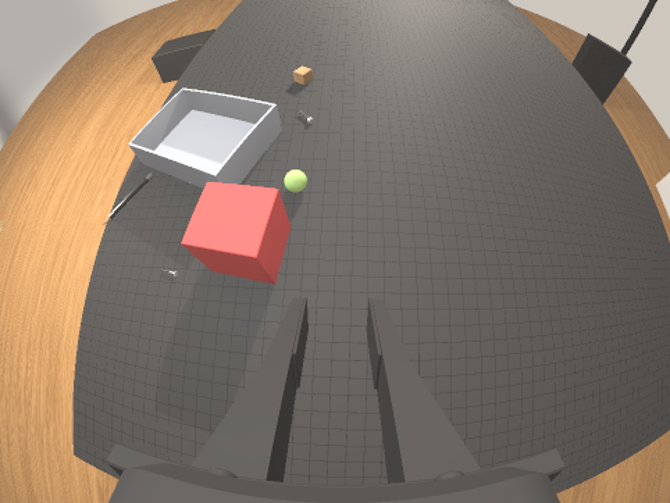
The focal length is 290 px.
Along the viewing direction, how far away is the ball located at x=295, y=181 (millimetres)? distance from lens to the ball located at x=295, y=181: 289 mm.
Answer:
289
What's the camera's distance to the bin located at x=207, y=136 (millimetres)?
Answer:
348
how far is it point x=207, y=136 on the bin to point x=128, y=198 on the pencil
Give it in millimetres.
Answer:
134
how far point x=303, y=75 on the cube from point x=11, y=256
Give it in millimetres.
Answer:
2137
